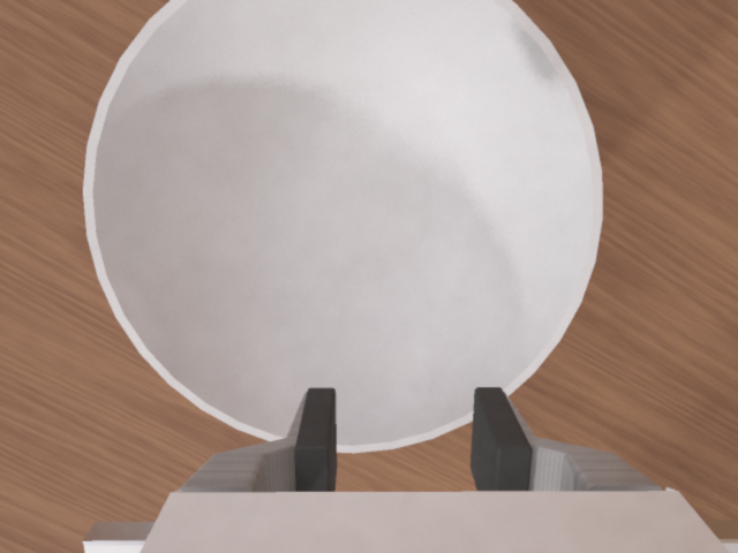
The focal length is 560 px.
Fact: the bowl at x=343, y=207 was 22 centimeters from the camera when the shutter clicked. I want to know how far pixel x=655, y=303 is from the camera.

Along the camera's viewing axis, pixel x=655, y=303 is 23.4 centimeters out.

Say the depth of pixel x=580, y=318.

Pixel x=580, y=318 is at a depth of 23.6 centimeters.

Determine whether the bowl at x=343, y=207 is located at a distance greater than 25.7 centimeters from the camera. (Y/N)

N

